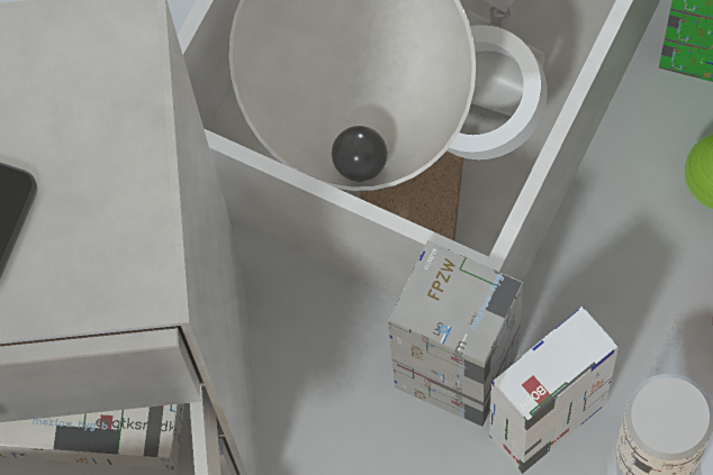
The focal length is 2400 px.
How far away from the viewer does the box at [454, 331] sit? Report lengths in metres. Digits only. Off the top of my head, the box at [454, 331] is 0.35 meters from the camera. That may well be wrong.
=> 1.72
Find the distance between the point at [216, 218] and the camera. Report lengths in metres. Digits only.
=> 1.68
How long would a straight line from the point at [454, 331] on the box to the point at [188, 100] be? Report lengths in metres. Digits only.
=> 0.3
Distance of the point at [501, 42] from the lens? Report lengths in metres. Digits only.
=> 1.88
